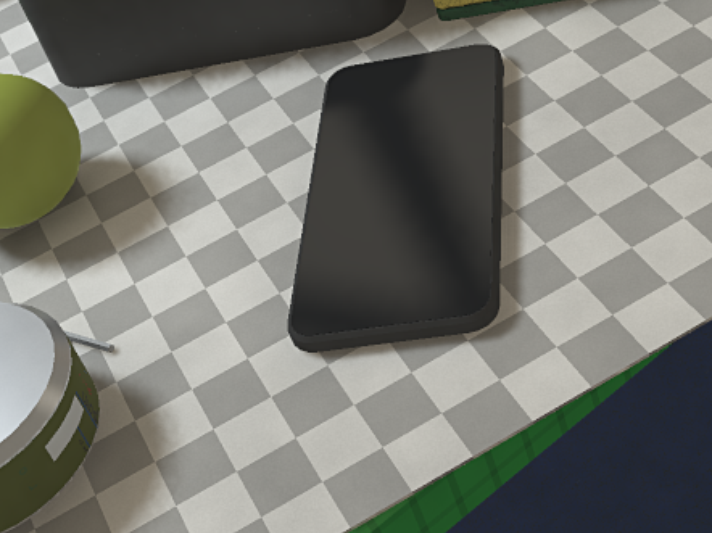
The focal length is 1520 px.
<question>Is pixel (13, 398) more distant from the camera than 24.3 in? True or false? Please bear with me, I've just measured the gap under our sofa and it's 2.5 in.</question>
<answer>false</answer>
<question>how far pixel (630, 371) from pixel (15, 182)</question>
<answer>9.7 in</answer>
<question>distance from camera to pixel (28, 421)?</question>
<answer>19.5 in</answer>
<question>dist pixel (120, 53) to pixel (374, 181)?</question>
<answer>6.4 in</answer>
